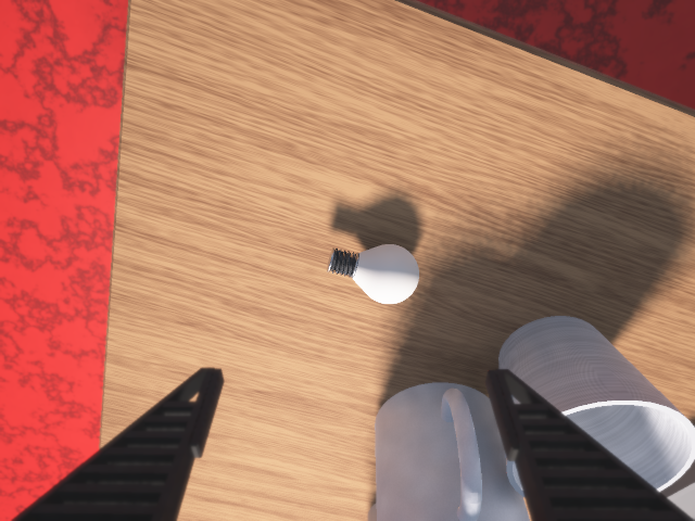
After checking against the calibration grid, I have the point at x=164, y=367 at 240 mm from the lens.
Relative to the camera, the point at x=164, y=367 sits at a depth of 240 mm.
